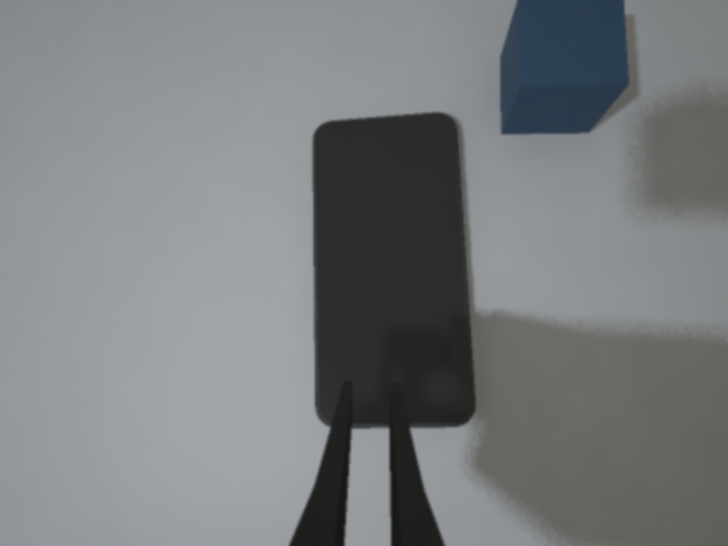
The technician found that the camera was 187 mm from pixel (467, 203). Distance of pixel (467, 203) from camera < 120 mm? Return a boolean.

false

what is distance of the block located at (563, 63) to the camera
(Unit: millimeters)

155 mm

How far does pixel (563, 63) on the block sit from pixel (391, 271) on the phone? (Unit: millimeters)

95 mm

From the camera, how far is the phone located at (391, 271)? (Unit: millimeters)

179 mm

